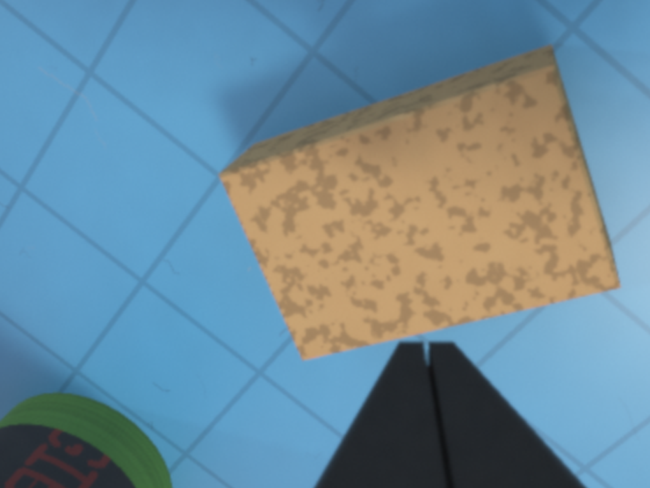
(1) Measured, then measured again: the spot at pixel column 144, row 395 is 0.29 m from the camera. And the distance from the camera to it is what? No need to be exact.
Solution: 0.29 m
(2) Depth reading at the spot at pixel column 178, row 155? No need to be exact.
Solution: 0.24 m
